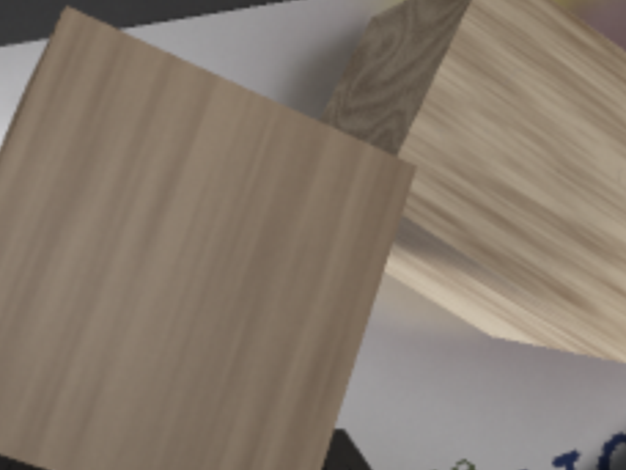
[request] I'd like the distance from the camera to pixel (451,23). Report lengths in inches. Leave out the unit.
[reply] 4.9
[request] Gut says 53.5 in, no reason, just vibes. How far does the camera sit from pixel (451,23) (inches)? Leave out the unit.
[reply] 4.9
